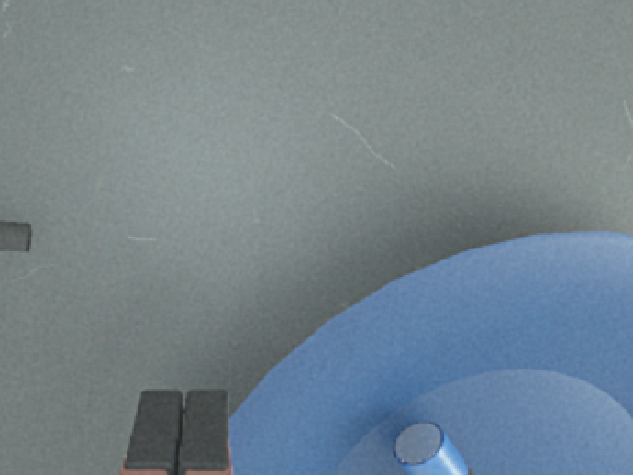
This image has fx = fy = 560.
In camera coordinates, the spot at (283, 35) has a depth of 5.1 in.
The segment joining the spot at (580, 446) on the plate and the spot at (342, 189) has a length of 4.3 in.
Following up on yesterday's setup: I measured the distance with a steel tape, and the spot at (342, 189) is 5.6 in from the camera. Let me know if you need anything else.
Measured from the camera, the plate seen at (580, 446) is 7.1 in away.
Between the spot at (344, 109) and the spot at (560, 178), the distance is 2.5 in.
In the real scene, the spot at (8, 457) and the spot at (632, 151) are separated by 7.1 in, point to point.
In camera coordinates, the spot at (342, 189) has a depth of 5.6 in.
